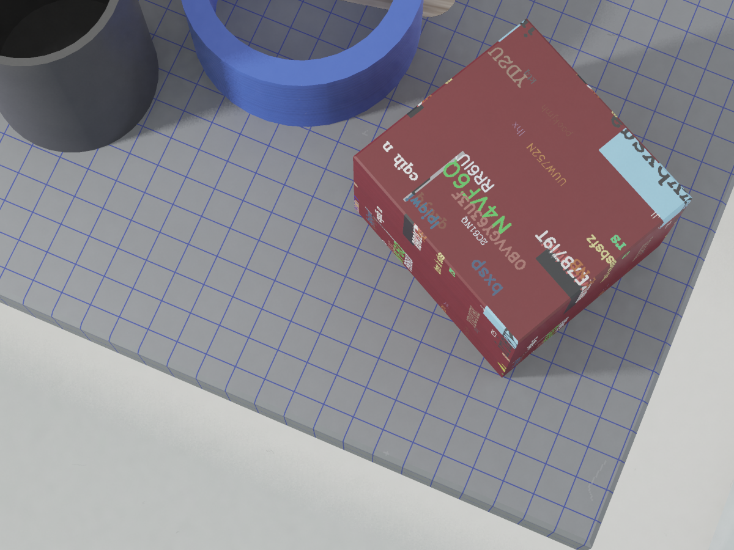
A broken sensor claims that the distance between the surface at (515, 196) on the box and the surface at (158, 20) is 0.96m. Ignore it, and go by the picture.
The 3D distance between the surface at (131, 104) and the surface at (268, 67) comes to 0.062m.
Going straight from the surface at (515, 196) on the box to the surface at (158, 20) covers 0.184m.
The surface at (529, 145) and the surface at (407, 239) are 0.059m apart.
